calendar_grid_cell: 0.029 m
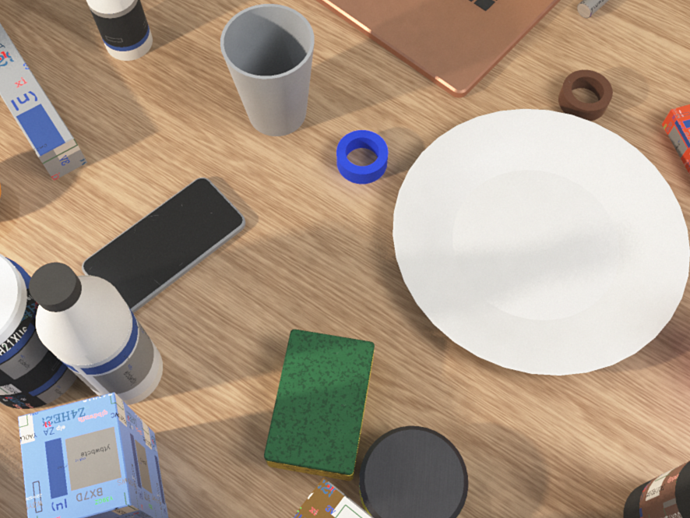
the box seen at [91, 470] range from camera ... 0.546 m
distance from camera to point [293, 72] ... 0.705 m
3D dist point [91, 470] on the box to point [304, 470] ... 0.177 m
